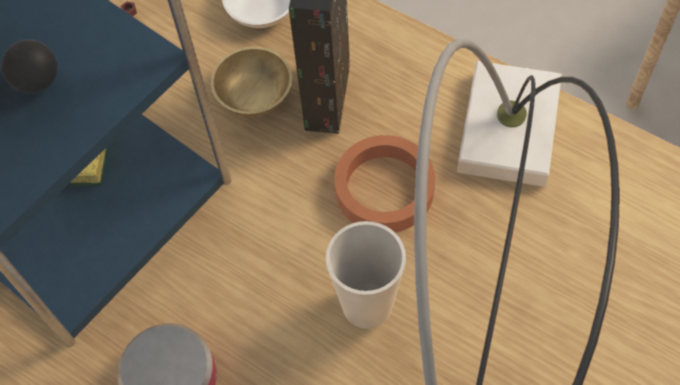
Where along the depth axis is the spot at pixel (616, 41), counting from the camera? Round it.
2.18 m
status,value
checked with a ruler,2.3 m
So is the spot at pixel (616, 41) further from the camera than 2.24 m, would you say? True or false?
true
